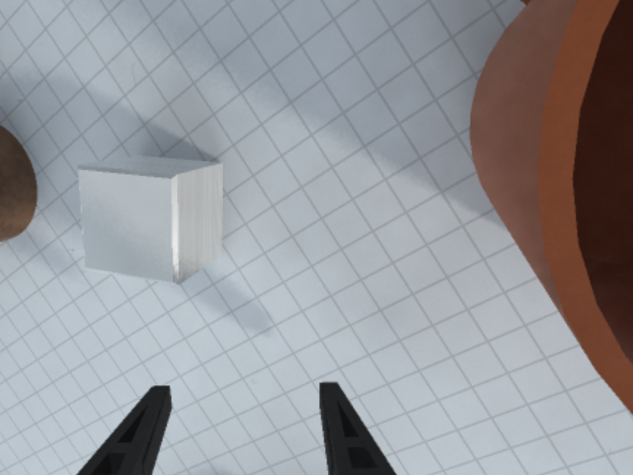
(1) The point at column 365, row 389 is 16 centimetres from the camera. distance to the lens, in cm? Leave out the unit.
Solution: 16
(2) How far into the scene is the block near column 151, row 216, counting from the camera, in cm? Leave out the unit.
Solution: 12.6
